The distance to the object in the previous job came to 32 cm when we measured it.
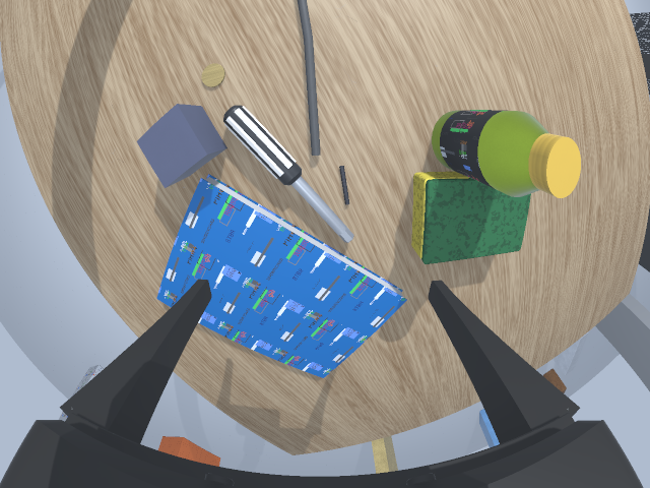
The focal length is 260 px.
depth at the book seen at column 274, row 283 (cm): 22
